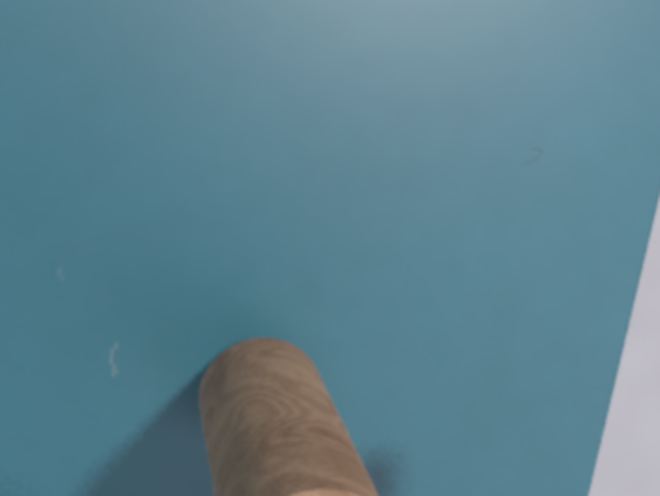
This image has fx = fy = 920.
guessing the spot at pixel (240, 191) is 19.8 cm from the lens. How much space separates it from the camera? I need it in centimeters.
Depth: 19.3 cm.

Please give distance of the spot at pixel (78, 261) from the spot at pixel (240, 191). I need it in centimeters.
~3.7 cm

